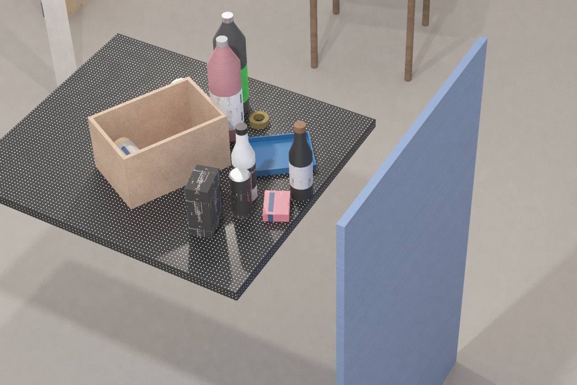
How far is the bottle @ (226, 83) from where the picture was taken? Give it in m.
roughly 3.36 meters
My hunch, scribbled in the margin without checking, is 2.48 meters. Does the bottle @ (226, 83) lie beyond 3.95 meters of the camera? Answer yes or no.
no
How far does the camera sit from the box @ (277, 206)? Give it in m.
roughly 3.27 meters
